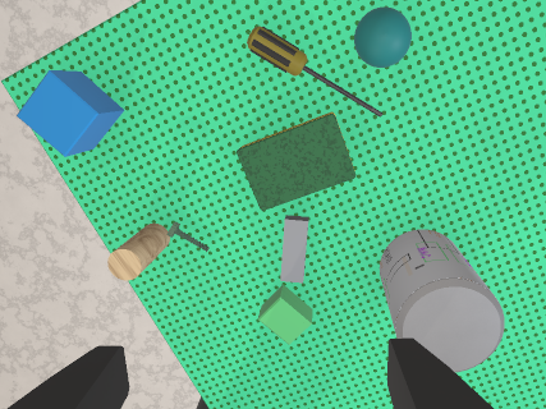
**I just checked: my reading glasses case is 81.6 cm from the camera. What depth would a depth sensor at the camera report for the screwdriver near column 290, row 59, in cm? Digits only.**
34

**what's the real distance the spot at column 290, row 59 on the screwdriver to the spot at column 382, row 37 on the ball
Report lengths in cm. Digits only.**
7.3

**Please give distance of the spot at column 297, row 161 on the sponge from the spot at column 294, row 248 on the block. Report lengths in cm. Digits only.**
8.2

